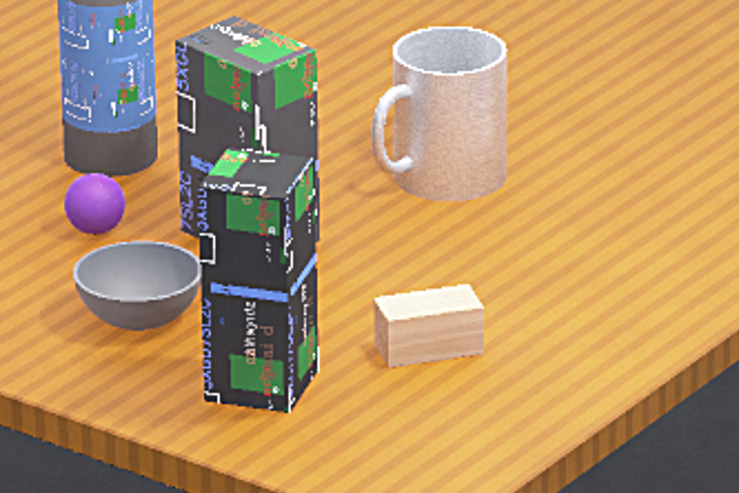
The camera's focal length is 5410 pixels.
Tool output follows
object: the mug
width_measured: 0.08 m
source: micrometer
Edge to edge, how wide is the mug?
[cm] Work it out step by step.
Actual size ≈ 8.0 cm (your figure)
So the width is 8.0 cm.
